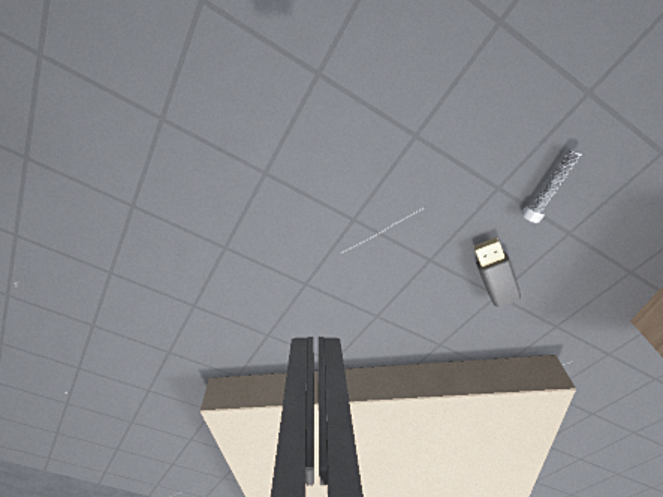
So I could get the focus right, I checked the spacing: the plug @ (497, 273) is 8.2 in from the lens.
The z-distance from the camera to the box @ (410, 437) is 10.6 in.
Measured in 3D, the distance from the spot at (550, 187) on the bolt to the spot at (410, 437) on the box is 7.4 in.
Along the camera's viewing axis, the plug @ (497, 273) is 8.2 in out.
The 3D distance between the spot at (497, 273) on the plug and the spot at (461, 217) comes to 1.5 in.
